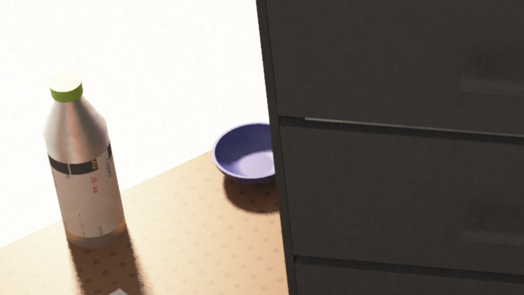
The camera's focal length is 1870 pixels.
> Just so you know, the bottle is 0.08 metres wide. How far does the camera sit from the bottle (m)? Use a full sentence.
Relative to the camera, the bottle sits at a depth of 2.4 metres.
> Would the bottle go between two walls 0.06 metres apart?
No.
